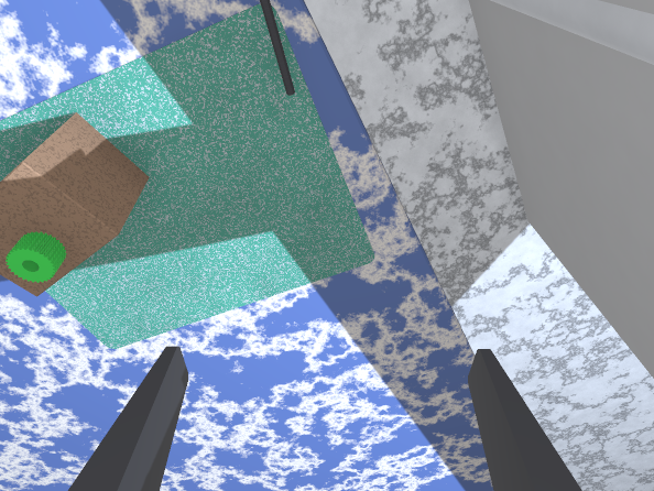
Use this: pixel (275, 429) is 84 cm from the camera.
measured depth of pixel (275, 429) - 84 cm
